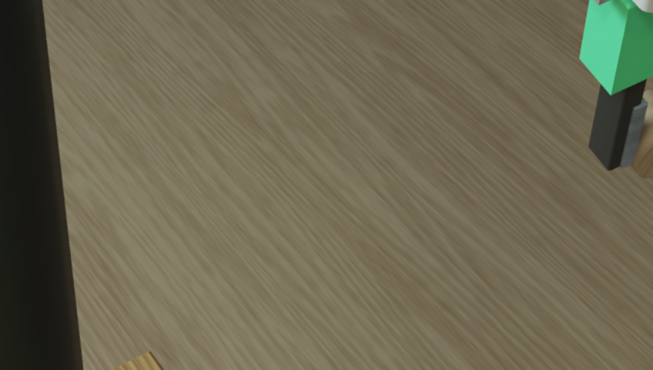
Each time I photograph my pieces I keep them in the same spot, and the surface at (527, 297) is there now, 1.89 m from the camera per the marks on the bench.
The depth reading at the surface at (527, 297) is 1.89 m.
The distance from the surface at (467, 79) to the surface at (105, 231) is 0.67 m.
